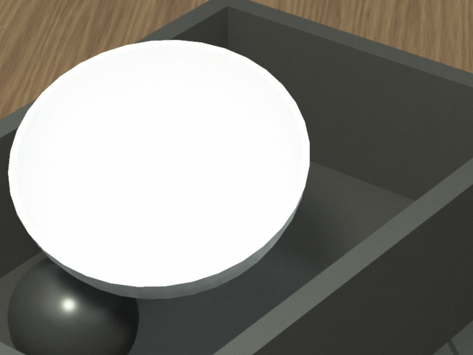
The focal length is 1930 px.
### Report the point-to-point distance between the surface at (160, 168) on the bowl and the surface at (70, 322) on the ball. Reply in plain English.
Straight line: 86 mm.

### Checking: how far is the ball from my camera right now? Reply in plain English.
The camera is 792 mm from the ball.

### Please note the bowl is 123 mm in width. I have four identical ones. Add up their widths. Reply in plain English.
It works out to 492 mm.

